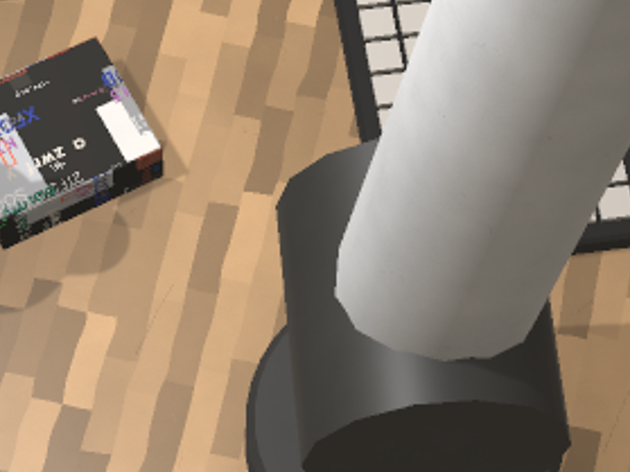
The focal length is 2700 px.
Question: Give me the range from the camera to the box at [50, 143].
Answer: 127 cm

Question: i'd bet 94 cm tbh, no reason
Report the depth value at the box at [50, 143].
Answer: 127 cm

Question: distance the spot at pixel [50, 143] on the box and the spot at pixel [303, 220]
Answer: 20.8 cm

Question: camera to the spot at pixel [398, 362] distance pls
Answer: 105.2 cm

